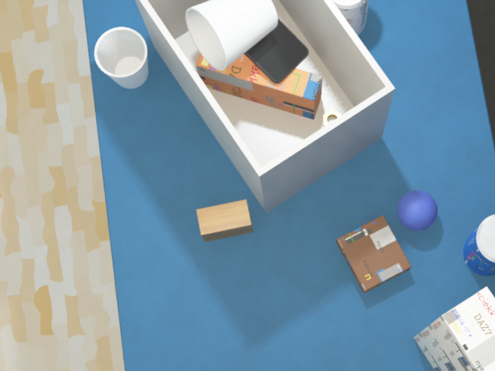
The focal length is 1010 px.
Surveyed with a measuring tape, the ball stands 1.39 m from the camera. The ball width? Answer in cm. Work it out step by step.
Distance = 139.0 cm (given)
Opposite edges: (397, 210), (437, 210)
Span in pixels = 437 - 397 = 40 px
Physical span = distance * span in pixels / focal length = 139.0 * 40 / 1010 = 5.5 cm
